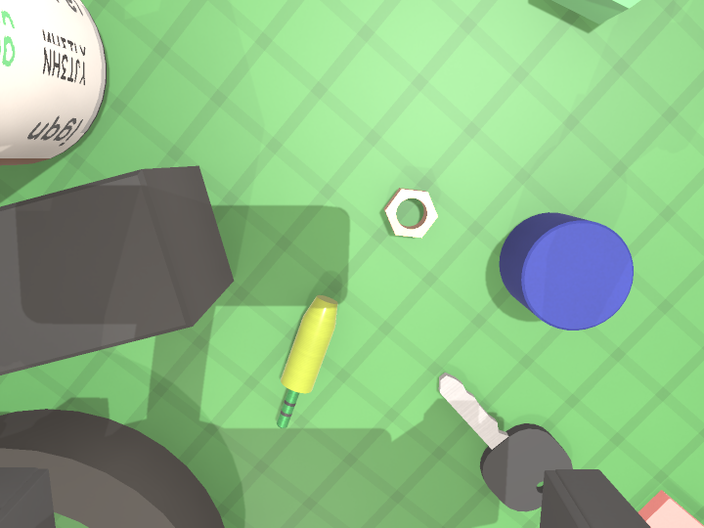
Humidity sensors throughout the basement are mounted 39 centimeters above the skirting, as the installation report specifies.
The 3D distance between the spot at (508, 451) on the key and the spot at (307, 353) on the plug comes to 7 centimeters.
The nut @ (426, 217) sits 15.8 centimeters from the camera.
